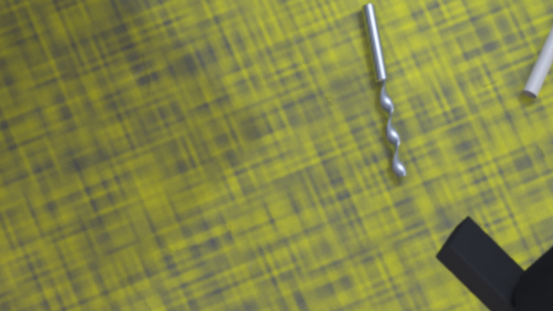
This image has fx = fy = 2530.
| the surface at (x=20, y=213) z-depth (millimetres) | 870 |
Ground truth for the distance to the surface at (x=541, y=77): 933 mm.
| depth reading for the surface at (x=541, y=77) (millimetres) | 933 |
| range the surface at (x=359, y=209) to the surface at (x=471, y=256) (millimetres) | 230 |
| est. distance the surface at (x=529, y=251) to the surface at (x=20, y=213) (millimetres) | 185 |
